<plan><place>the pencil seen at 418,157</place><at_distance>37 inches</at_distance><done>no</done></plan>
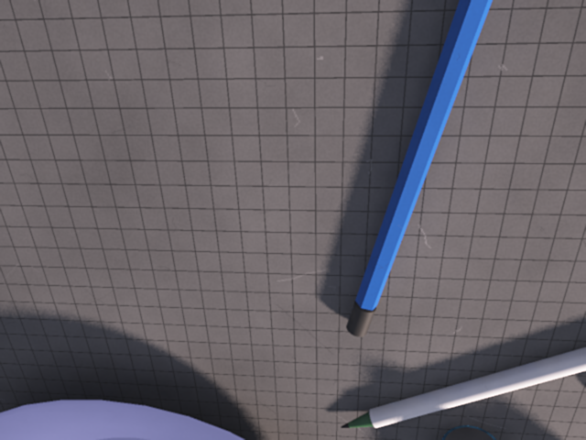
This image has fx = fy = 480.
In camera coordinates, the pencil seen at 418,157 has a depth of 6 inches.
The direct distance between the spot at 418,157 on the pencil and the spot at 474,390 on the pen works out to 4.3 inches.
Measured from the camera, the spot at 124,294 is 7.9 inches away.
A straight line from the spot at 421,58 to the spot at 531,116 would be 1.6 inches long.
